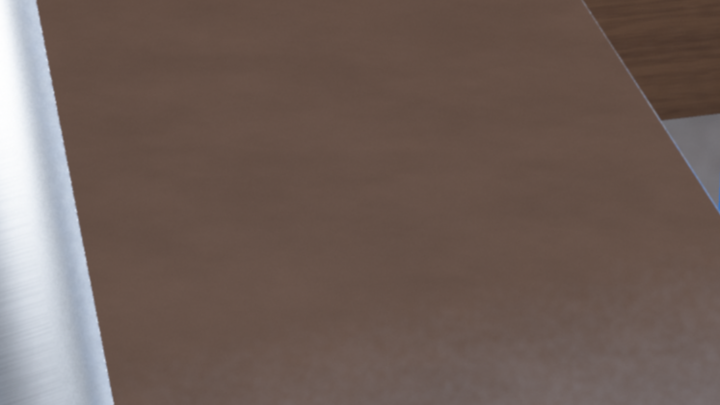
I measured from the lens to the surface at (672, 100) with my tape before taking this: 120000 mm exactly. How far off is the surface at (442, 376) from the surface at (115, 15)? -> 477 mm
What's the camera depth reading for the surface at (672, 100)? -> About 3866 mm, going by the photo. Is 120000 mm a typo?
